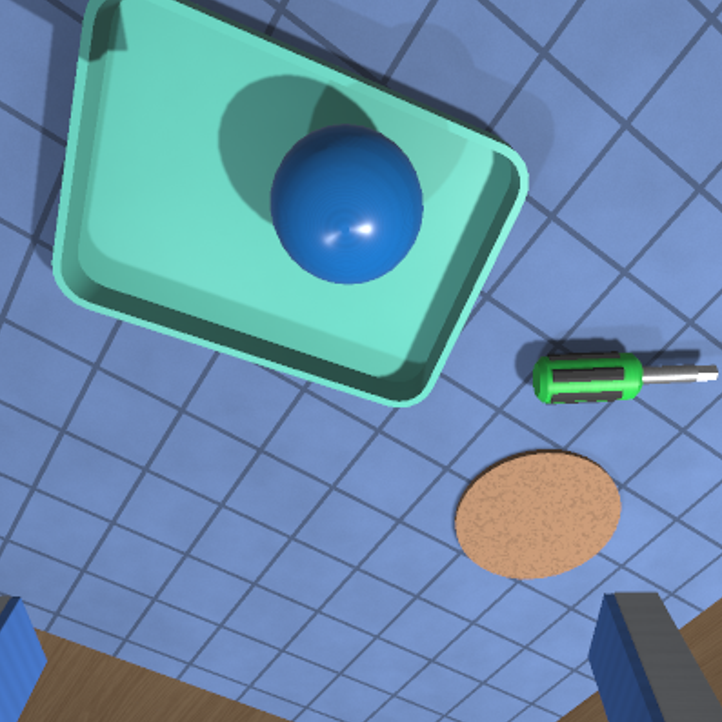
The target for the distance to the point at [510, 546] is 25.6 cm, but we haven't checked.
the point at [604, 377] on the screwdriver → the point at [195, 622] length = 28.7 cm
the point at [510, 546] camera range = 36.5 cm
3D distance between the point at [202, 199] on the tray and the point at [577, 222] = 15.8 cm
